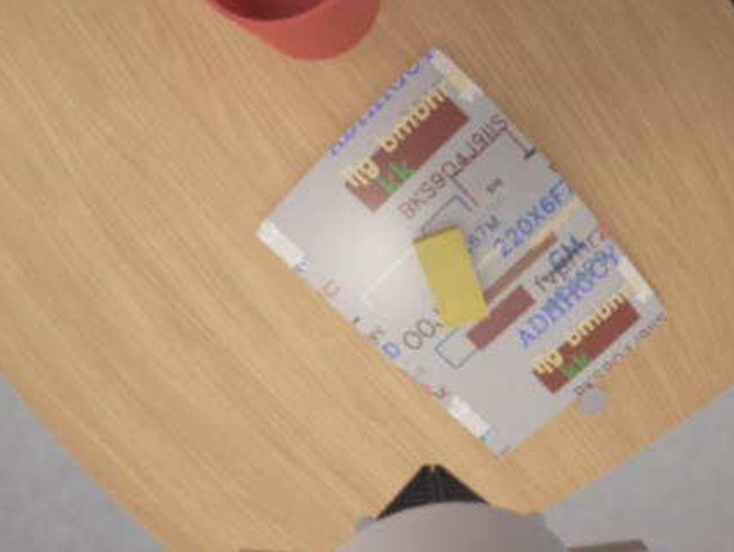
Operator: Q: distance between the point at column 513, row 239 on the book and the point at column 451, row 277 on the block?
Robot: roughly 5cm
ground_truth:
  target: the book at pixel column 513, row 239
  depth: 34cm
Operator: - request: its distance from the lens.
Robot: 34cm
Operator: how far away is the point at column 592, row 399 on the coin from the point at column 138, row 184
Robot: roughly 41cm
